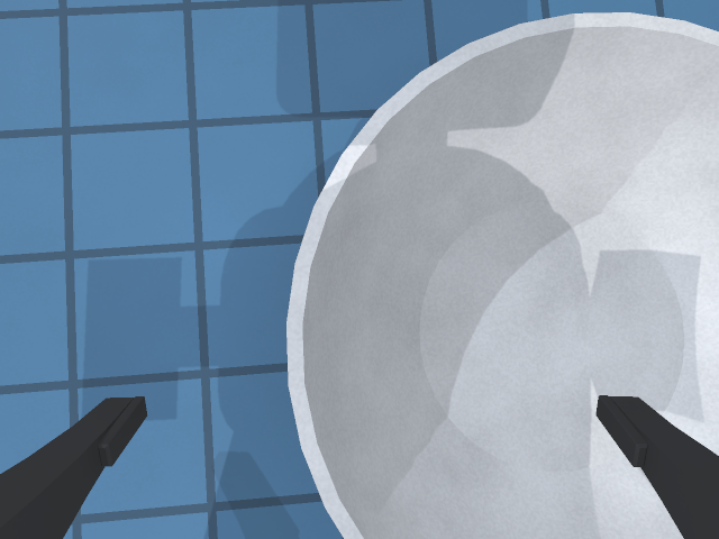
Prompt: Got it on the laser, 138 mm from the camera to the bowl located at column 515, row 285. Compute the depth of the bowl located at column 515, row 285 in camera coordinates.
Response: 138 mm

